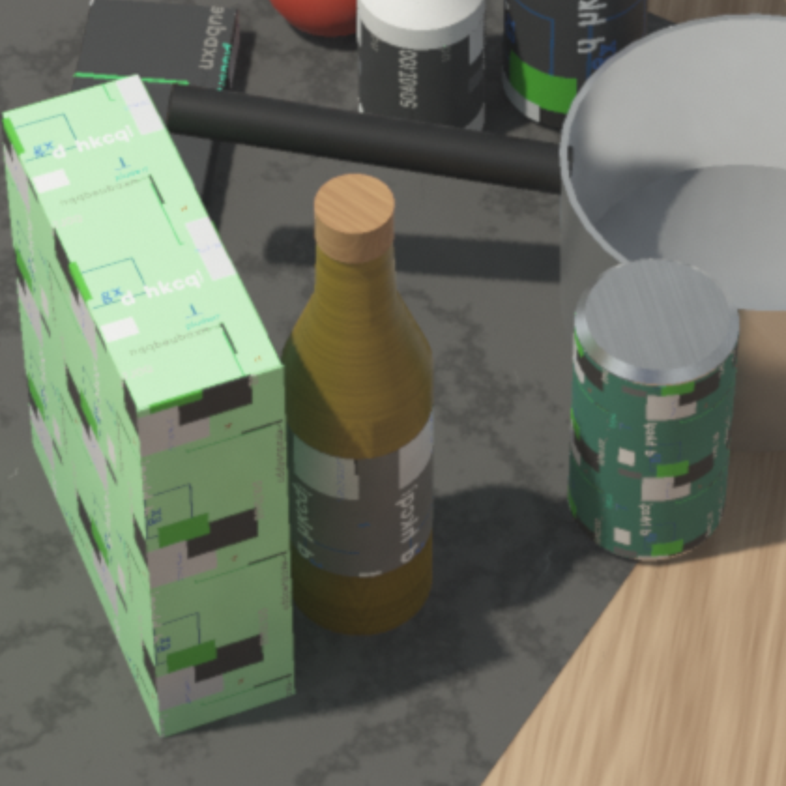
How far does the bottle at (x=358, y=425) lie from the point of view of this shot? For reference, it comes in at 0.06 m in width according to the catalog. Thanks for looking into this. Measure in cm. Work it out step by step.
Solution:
True span: about 6.0 cm (your figure)
Edges: (285, 408), (433, 402)
Span in pixels = sqrt((433 - 285)^2 + (408 - 402)^2) = 148 px
Focal length: about 4330 px
Depth = focal length * true span / span in pixels = 4330 * 6.0 / 148 = 175.5 cm
